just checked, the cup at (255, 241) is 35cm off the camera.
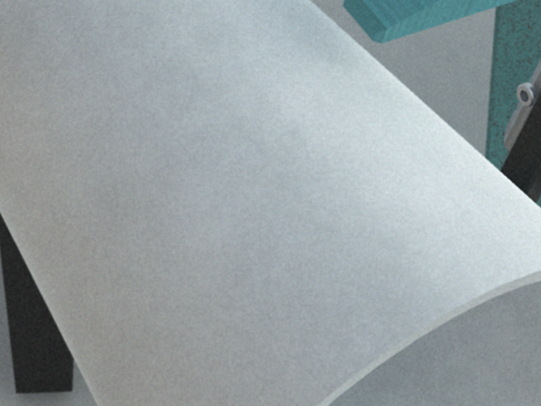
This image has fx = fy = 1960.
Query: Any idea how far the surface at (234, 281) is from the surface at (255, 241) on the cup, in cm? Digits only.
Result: 0.8
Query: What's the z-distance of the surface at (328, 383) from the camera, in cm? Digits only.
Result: 33.4
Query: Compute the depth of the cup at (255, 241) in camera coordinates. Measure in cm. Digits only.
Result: 35
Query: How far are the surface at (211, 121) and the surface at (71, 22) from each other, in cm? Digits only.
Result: 4
